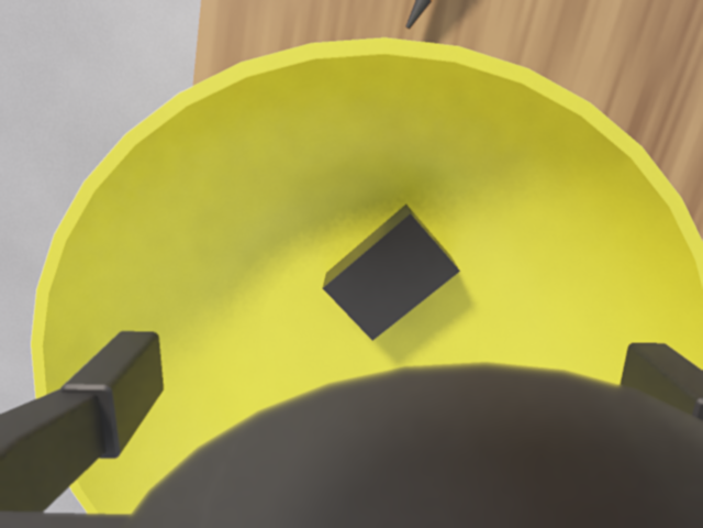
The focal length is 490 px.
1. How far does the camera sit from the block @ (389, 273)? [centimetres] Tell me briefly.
The camera is separated from the block @ (389, 273) by 14.1cm.
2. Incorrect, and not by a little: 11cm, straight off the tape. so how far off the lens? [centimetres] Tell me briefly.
The block @ (389, 273) is at a depth of 11cm.
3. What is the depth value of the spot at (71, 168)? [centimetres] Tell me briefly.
In camera coordinates, the spot at (71, 168) has a depth of 12.1cm.
